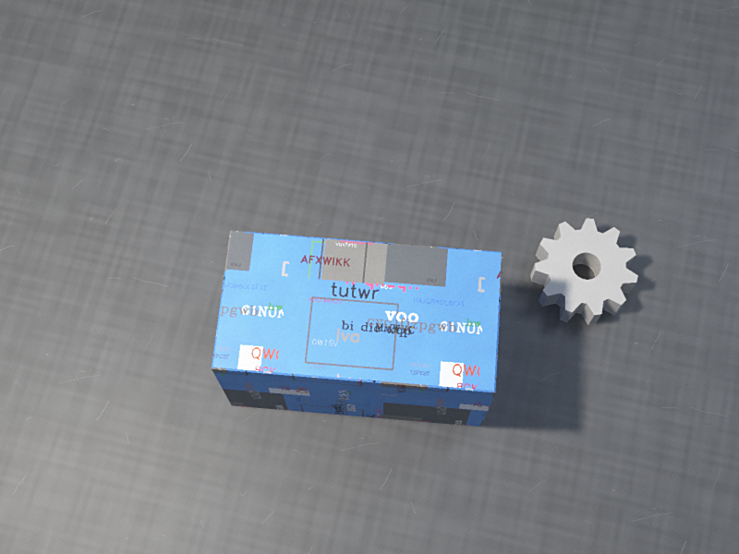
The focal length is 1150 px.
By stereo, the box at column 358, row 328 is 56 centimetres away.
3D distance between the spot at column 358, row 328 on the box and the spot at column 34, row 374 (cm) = 19.9
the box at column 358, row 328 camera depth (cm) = 56
